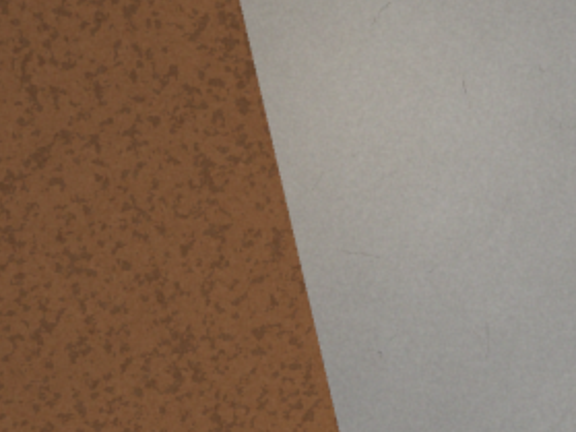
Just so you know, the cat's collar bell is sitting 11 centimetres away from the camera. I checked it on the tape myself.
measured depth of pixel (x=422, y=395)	29 centimetres.
